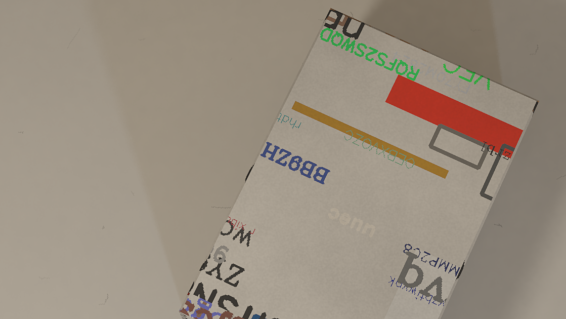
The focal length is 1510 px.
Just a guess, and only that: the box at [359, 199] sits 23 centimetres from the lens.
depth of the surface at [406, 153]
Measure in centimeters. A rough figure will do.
49 centimetres
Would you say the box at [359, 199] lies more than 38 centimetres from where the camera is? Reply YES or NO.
YES
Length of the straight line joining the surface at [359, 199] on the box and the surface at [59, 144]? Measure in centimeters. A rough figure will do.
13 centimetres
